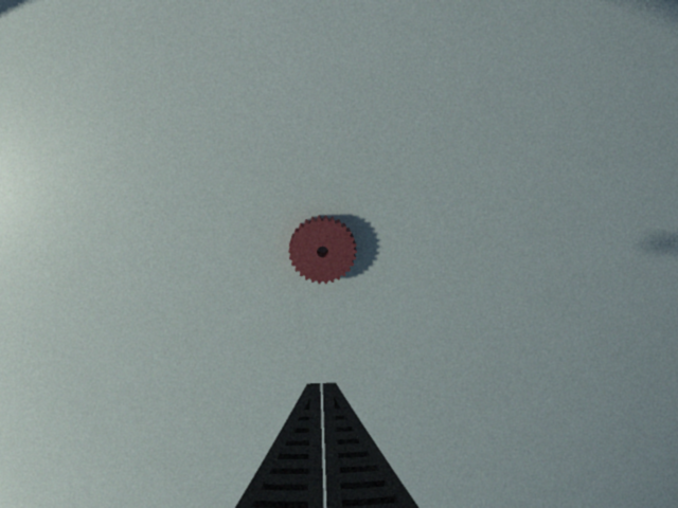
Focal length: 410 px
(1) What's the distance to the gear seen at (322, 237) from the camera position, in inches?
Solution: 10.8 inches.
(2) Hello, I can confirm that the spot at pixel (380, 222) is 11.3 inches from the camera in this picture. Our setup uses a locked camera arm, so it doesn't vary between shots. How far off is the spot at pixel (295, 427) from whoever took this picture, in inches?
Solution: 3.9 inches.
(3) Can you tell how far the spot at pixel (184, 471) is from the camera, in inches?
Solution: 13.7 inches.
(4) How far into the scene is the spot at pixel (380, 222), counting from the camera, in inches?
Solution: 11.3 inches.
